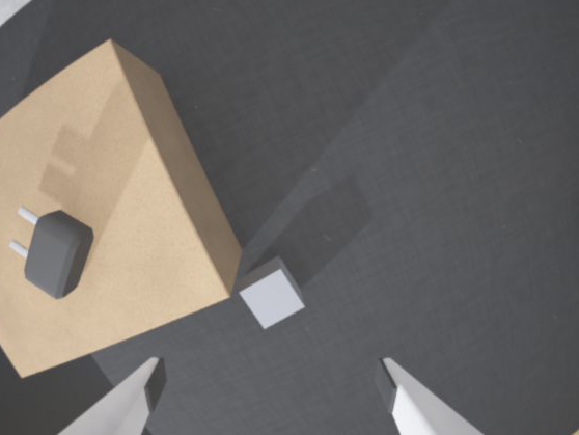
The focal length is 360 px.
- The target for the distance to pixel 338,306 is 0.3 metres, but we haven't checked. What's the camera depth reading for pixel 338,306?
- Depth: 0.257 metres.
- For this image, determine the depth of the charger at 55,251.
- Somewhere near 0.131 metres.
